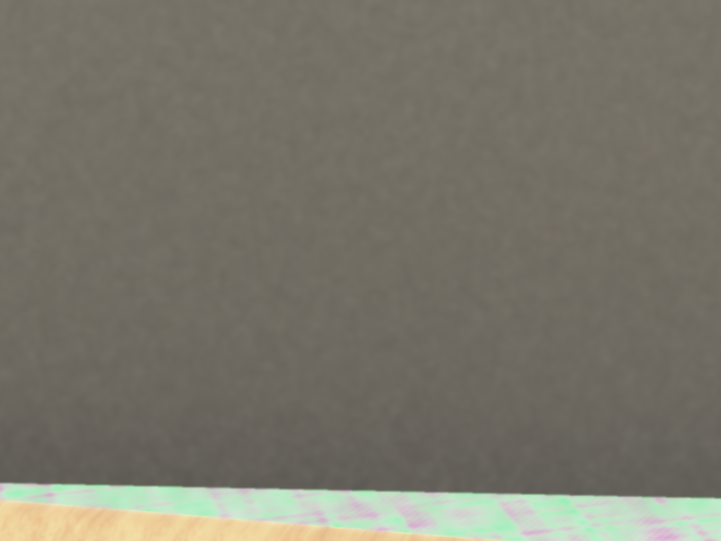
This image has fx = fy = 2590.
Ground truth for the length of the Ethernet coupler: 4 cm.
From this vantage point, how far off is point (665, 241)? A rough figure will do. Along the camera's viewing axis, point (665, 241) is 60 cm out.
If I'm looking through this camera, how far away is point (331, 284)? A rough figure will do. The distance between the lens and point (331, 284) is 62 cm.
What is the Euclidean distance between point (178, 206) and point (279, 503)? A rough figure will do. The distance from point (178, 206) to point (279, 503) is 8 cm.
